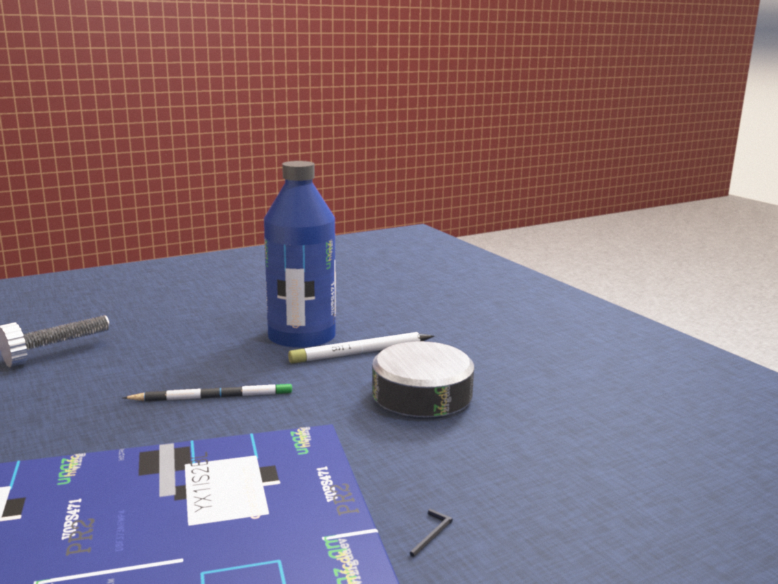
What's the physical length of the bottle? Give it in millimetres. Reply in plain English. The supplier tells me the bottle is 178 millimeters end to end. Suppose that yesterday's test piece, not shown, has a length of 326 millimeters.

178 millimeters, as you mentioned.

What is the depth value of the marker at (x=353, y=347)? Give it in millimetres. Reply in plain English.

The depth is 746 millimeters.

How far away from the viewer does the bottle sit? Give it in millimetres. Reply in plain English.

The camera is 737 millimeters from the bottle.

